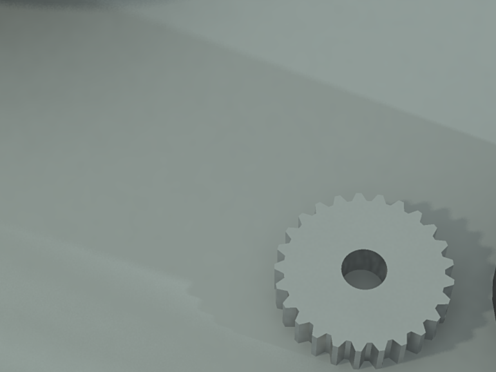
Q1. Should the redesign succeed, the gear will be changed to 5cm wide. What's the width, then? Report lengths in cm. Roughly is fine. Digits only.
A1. 4

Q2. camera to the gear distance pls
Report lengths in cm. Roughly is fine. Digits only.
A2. 26

